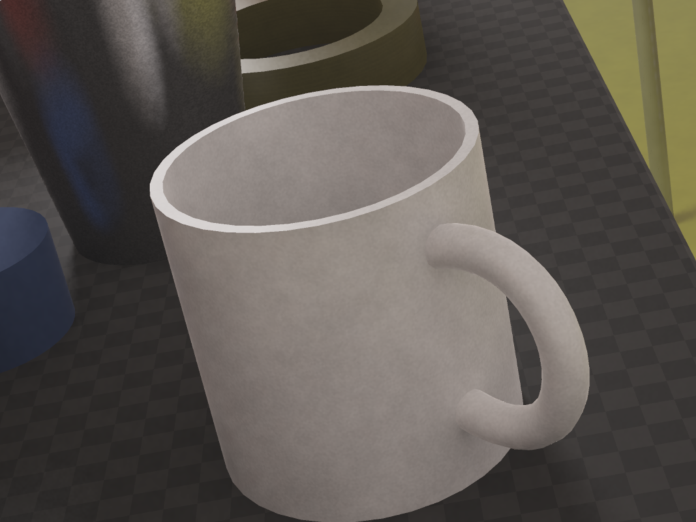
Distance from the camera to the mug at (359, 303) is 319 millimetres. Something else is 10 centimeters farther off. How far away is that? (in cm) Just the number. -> 41.9
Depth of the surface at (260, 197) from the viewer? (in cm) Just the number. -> 38.3
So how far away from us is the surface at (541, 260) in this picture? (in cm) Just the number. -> 43.9
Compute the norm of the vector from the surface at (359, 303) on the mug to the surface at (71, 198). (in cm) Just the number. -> 18.8
